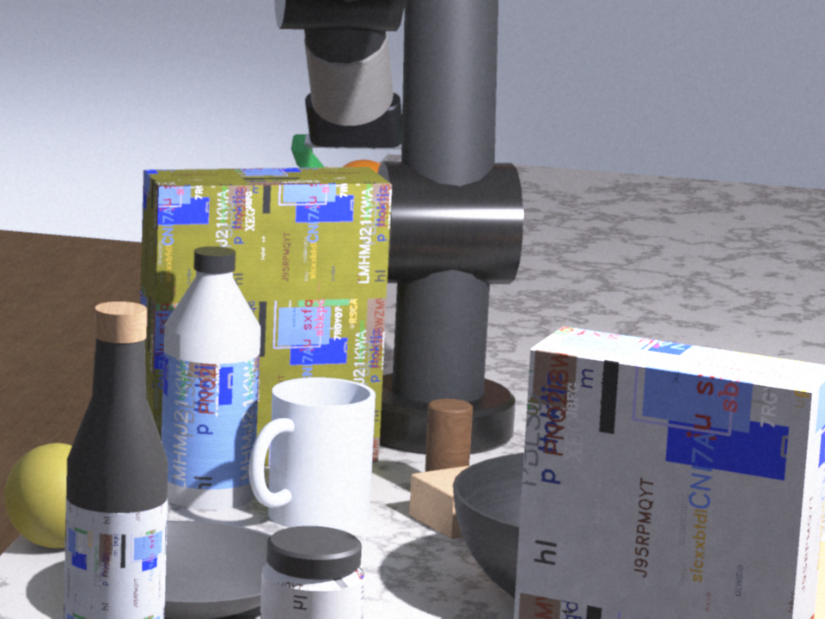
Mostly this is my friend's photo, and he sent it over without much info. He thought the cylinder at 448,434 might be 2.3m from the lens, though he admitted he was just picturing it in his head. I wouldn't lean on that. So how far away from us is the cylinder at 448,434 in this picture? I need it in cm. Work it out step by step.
Real size ≈ 5.0 cm
Edges: (447, 469), (450, 399)
Size in the image = √((450 - 447)² + (469 - 399)²) = 70 px
Focal length ≈ 2790 px
Depth = focal length · real size / size in the image = 2790 · 5.0 / 70 = 199.3 cm
